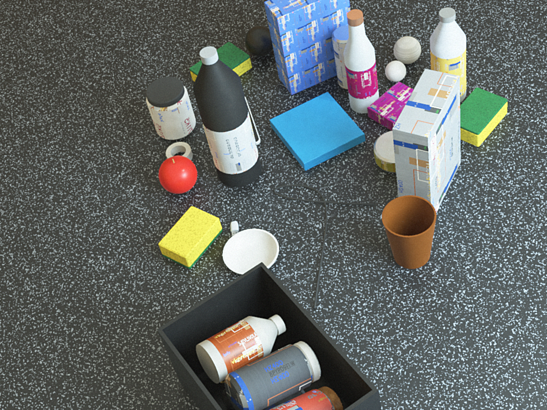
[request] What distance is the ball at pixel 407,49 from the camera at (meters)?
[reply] 2.04
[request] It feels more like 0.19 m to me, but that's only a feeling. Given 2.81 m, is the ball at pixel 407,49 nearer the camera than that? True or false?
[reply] True.
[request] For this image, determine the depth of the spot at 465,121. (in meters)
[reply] 1.9
